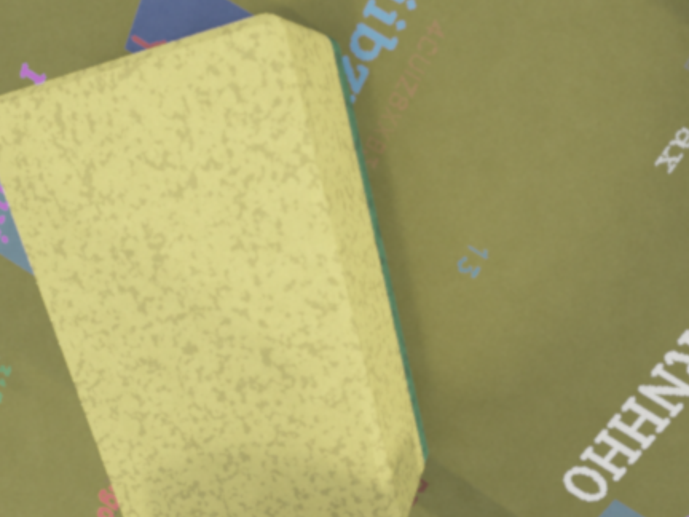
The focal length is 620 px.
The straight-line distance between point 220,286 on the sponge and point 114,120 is 3.9 centimeters.
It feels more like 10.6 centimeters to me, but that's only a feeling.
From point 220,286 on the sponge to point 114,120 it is 3.9 centimeters.
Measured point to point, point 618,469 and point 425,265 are 7.3 centimeters apart.
